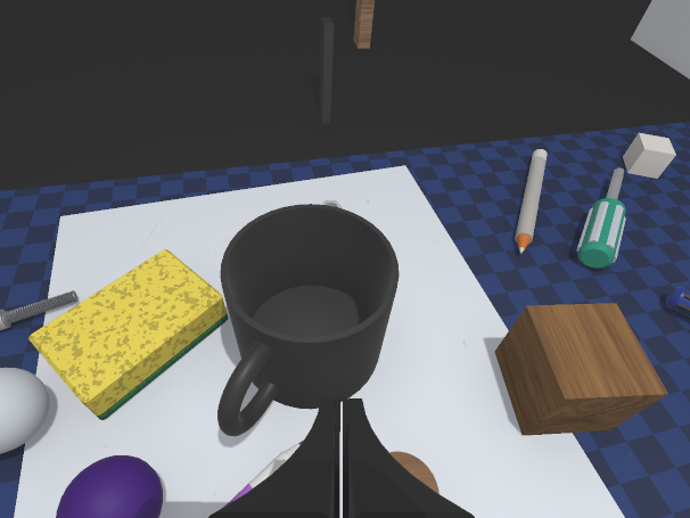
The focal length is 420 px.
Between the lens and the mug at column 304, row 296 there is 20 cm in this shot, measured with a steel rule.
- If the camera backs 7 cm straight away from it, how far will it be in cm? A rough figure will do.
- 27 cm
